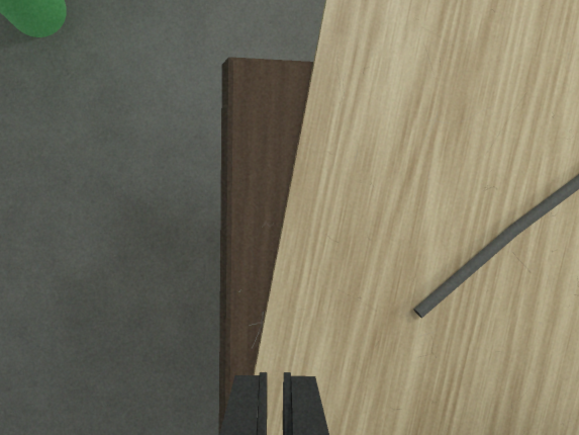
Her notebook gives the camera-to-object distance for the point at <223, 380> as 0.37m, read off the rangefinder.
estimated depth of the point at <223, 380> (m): 0.37
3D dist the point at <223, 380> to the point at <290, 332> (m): 0.06
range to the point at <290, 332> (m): 0.36
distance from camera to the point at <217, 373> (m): 1.36
